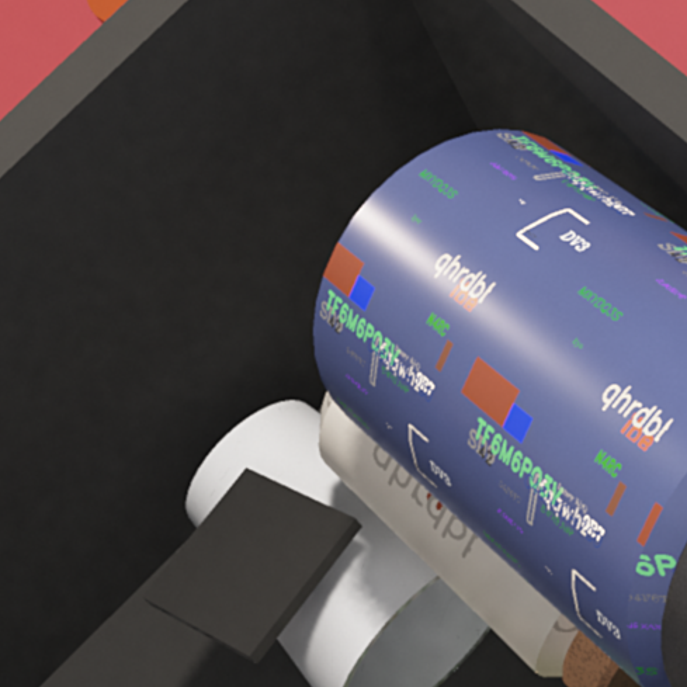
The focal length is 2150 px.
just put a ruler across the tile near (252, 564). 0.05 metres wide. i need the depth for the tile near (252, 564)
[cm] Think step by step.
Actual span ~ 5.0 cm (given)
Edge pixels: (199, 631), (303, 495)
Span in pixels = sqrt((303 - 199)**2 + (631 - 495)**2) = 171 px
Depth = focal length * actual span / span in pixels = 2150 * 5.0 / 171 = 62.9 cm
